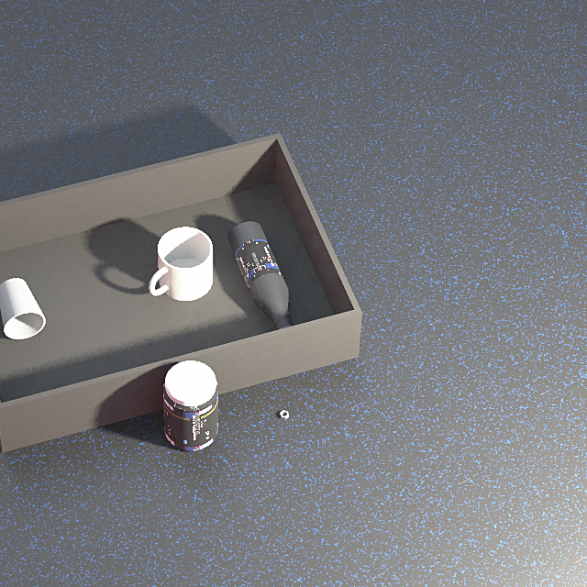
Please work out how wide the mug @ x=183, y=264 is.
9cm
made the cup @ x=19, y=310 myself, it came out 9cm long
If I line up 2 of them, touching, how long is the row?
18cm
